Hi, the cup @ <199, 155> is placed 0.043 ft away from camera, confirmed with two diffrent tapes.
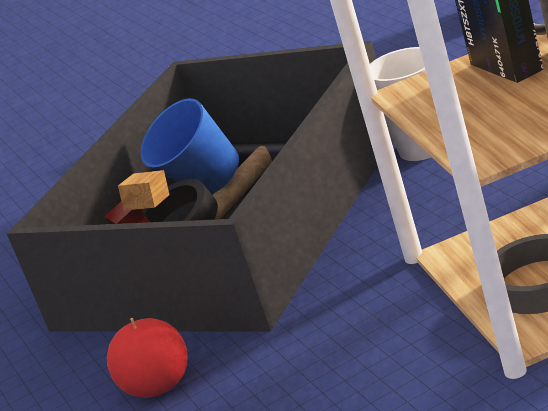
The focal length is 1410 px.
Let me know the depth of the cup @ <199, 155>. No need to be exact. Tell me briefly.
It looks closer to 5 ft, so I'd double-check that 0.043 ft.
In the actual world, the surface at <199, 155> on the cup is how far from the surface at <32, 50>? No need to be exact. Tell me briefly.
Roughly 3 ft in a straight line.
